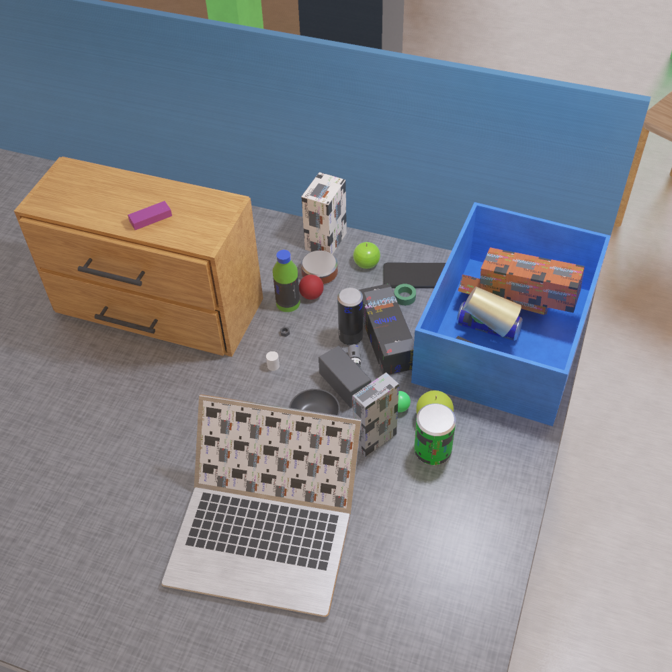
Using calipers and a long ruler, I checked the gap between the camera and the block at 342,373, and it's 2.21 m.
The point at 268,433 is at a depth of 2.01 m.
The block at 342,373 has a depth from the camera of 2.21 m.
